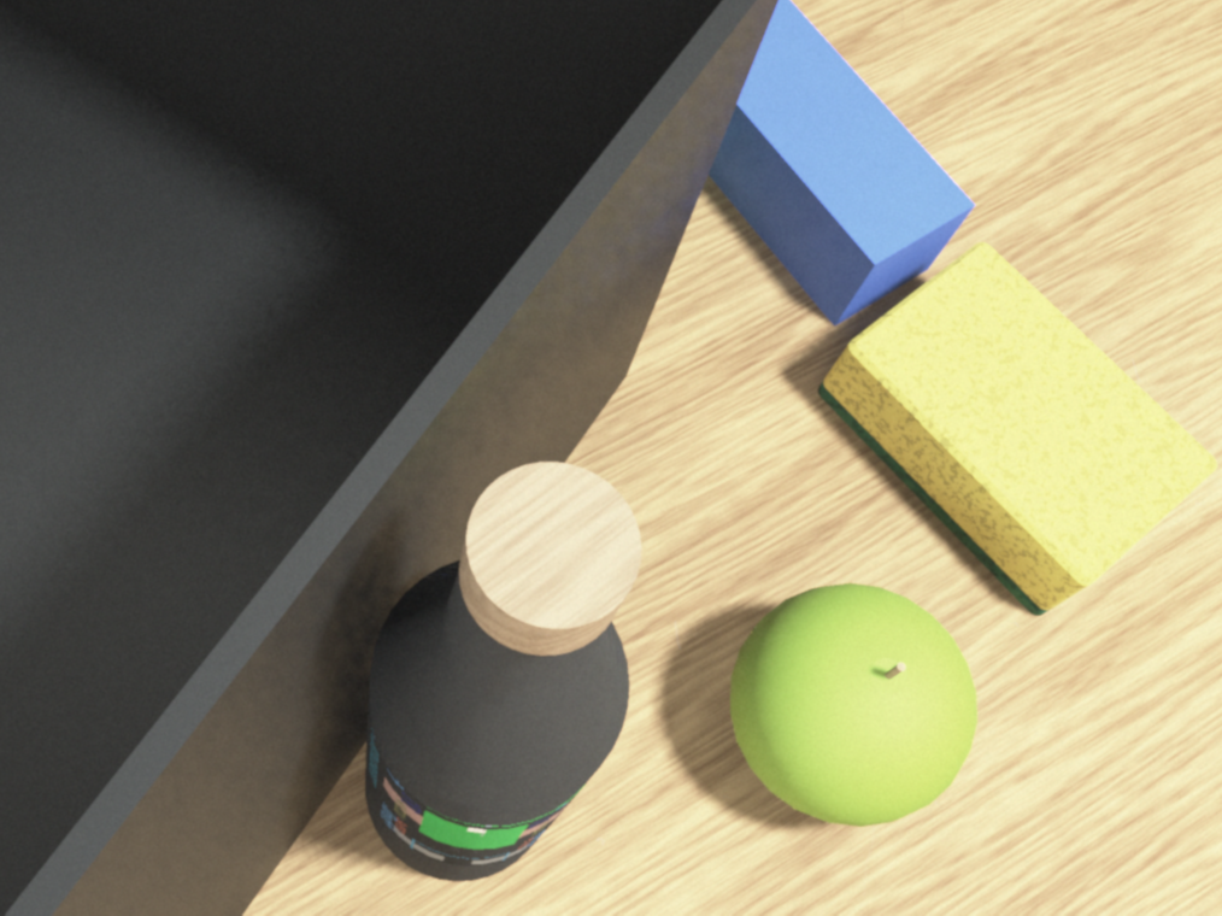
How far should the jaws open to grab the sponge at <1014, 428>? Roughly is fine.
11 centimetres
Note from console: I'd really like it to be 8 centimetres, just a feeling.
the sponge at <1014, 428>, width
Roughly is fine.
11 centimetres
